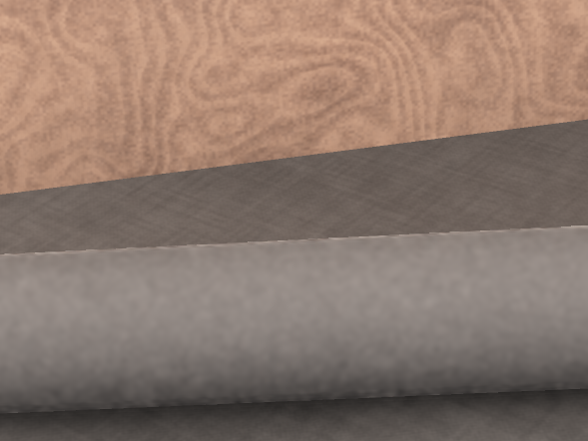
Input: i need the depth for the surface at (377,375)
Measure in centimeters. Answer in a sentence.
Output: Measured from the camera, the surface at (377,375) is 23.9 centimeters away.
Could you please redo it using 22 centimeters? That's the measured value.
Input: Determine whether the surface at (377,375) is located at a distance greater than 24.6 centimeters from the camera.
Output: No
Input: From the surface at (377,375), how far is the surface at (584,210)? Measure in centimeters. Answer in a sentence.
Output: The surface at (377,375) and the surface at (584,210) are 7 centimeters apart.
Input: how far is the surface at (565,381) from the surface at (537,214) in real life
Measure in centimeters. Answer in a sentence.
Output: Going straight from the surface at (537,214) to the surface at (565,381) covers 5.7 centimeters.
